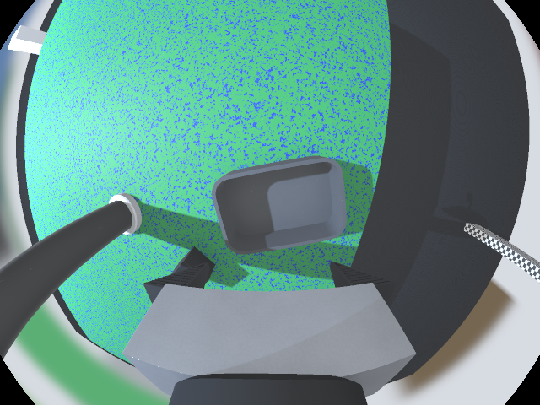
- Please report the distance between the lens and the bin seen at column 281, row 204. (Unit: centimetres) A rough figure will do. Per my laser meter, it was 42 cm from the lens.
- No need to estimate: it's 42 cm.
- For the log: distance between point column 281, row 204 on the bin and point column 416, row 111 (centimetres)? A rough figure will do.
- 193 cm
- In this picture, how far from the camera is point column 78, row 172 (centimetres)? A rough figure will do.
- The camera is 40 cm from point column 78, row 172.
